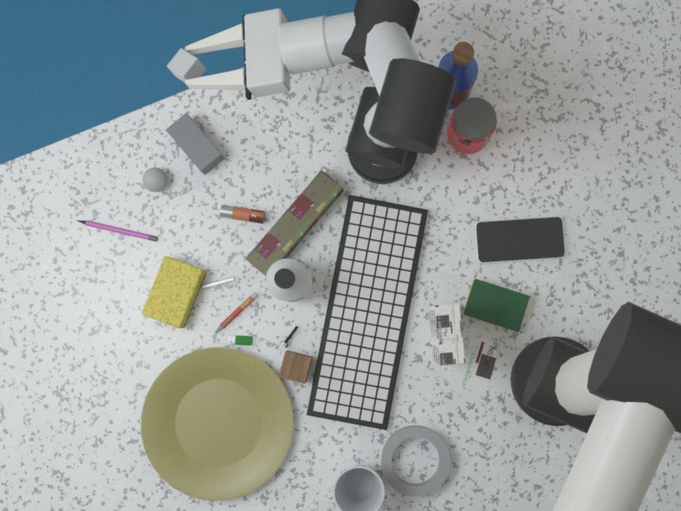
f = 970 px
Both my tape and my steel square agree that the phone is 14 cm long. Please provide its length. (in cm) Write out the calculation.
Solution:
True span ≈ 14.0 cm (given)
There's nothing to calculate: the length is 14.0 cm.
